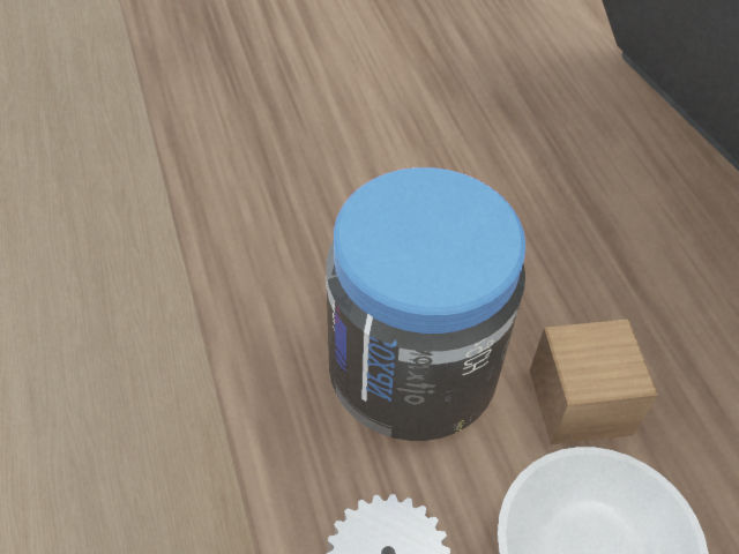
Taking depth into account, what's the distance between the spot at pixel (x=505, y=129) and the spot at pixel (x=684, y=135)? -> 0.1 meters.
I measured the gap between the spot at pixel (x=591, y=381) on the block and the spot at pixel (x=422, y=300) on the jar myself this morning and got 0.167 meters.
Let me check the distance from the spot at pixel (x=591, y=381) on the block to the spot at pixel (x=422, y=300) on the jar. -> 0.167 meters.
